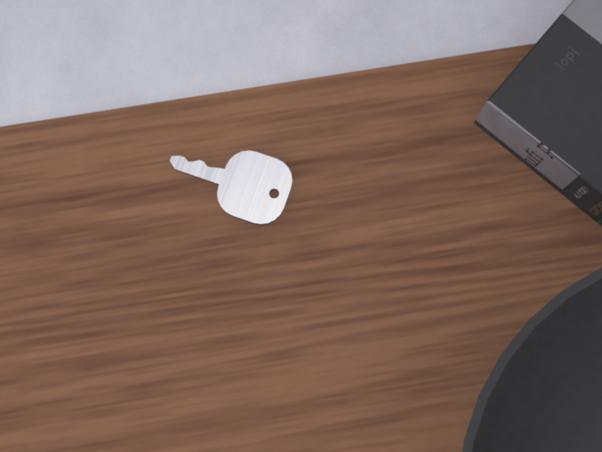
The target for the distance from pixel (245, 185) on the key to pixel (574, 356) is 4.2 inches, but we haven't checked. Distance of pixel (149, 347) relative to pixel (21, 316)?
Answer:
2 inches
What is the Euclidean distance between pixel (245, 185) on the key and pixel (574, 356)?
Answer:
5.4 inches
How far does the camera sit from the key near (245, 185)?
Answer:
14.4 inches
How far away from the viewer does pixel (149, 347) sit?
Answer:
14.2 inches
